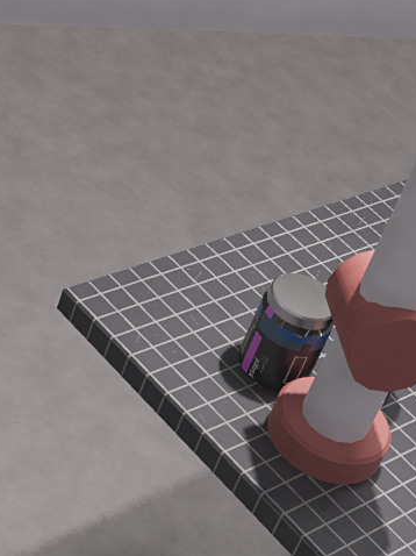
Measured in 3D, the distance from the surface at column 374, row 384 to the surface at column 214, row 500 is 1.41 metres.
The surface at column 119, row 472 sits 2.85 metres from the camera.
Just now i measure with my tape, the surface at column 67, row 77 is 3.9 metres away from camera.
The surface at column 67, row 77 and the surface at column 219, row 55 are 0.49 metres apart.
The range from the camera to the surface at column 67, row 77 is 3.9 metres.
